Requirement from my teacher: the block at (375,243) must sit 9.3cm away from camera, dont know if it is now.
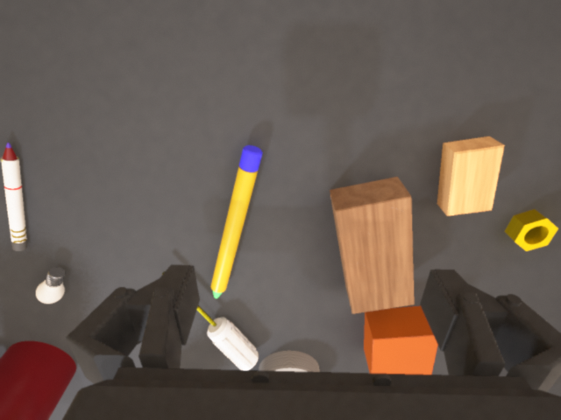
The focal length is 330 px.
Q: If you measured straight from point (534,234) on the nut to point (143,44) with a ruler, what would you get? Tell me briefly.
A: Looks like 30.1cm.
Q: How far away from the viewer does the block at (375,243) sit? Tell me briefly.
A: That's 22.5cm.
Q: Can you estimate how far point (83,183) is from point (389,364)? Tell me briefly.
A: 28.7cm or so.
